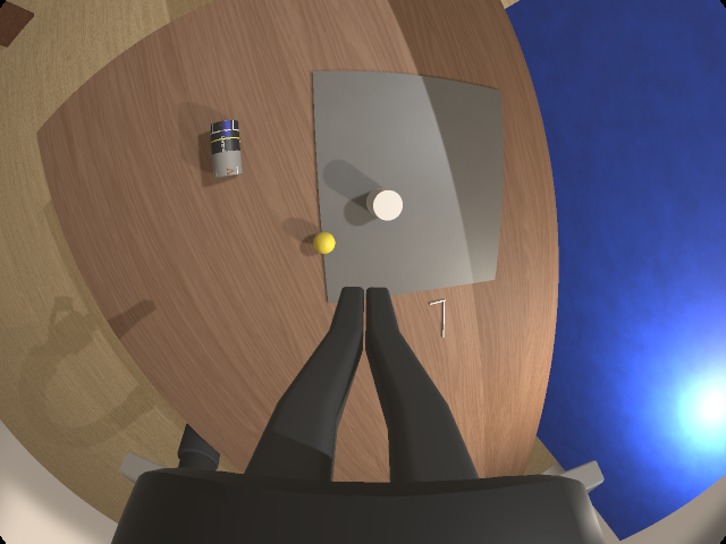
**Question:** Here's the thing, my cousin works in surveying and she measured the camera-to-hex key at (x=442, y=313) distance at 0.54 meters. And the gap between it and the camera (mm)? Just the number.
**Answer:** 540

